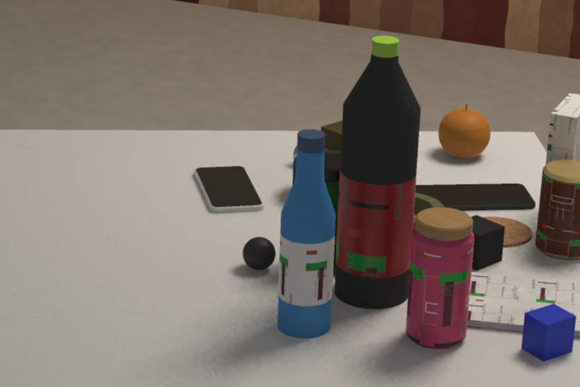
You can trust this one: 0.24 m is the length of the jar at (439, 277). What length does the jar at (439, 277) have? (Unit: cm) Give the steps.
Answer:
Real span = 24.0 cm, as given
So the length is 24.0 cm.
